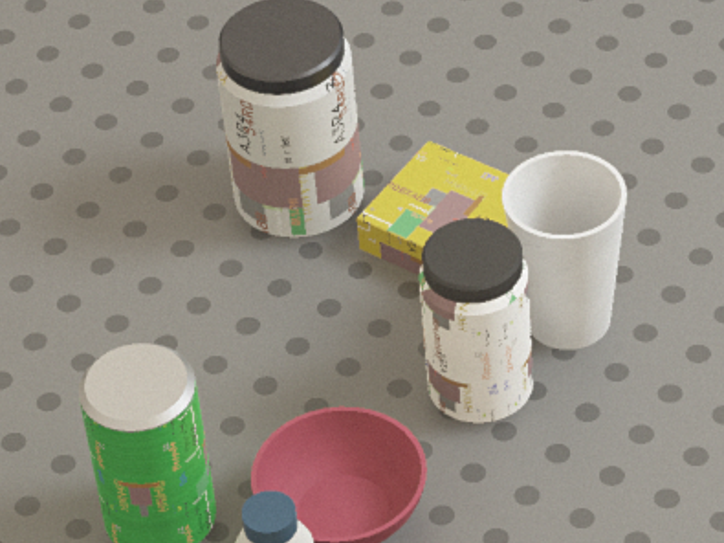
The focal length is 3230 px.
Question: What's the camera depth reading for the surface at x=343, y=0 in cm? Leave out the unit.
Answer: 221

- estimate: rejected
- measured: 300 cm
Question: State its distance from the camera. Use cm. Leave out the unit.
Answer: 300

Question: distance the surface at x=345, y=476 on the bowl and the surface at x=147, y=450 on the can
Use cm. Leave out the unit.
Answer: 21

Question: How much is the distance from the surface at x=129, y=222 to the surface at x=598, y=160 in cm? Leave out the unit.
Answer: 44

